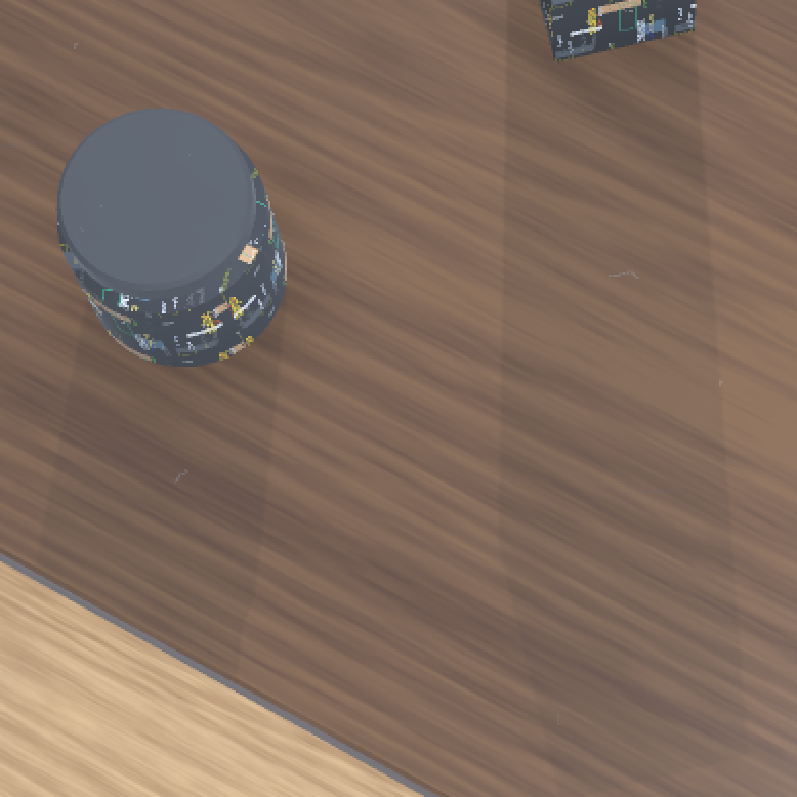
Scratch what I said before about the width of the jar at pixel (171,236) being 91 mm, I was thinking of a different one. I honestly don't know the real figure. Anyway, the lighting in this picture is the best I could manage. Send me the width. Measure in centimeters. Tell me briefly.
Around 8.4 centimetres across.

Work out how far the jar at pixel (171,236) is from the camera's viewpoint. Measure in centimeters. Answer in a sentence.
The jar at pixel (171,236) sits about 115.2 centimetres away.

